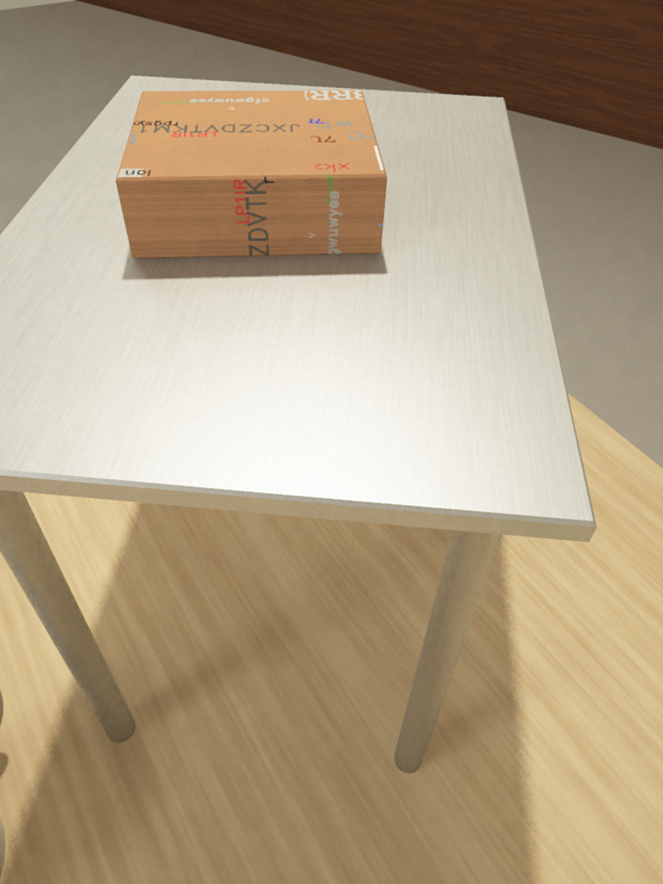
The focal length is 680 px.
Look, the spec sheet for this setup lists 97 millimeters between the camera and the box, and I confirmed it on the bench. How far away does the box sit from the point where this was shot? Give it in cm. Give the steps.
Distance ≈ 9.7 cm, as given
There's nothing to calculate: the depth is 9.7 cm.
